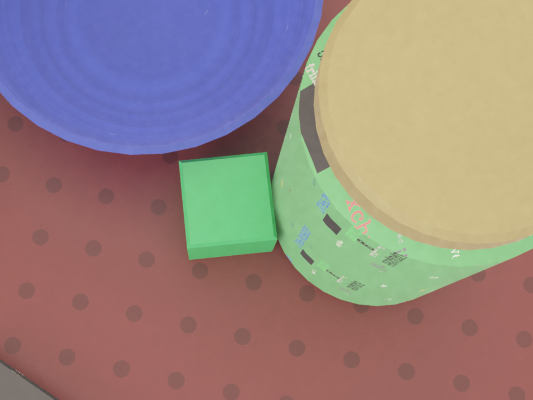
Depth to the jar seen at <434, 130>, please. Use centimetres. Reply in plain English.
About 23.1 cm.
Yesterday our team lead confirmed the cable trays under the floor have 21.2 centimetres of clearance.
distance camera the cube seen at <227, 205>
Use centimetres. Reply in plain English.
That's 34.6 cm.
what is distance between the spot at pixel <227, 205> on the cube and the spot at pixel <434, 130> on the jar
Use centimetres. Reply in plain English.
Roughly 12.9 cm in a straight line.
